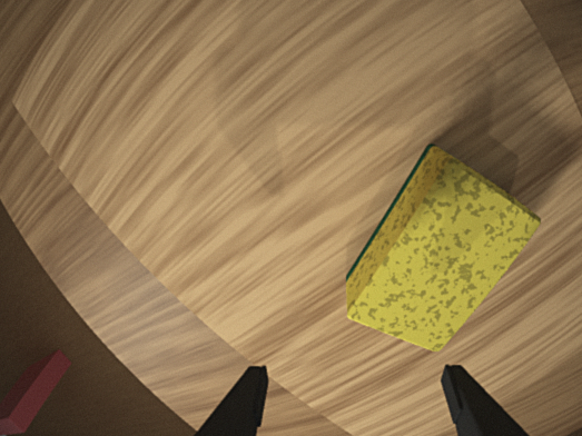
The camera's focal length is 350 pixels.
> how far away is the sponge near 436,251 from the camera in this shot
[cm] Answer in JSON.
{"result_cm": 14.3}
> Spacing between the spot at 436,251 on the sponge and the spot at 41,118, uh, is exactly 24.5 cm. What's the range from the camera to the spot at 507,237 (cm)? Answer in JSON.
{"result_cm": 13.6}
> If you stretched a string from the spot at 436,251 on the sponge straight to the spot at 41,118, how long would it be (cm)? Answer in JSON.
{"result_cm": 24.5}
